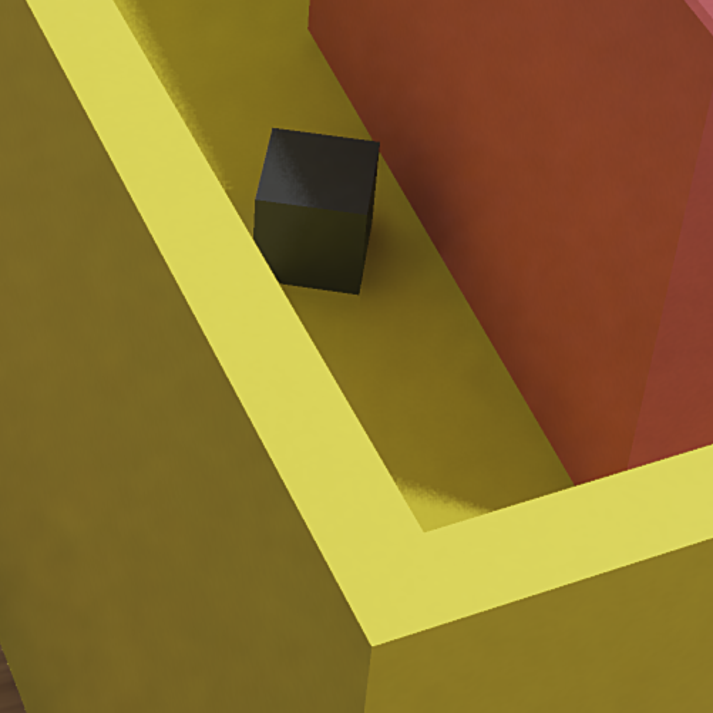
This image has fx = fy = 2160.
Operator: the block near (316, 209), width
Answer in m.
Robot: 0.017 m
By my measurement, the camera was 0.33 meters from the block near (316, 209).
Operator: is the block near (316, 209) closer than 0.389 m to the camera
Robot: Yes
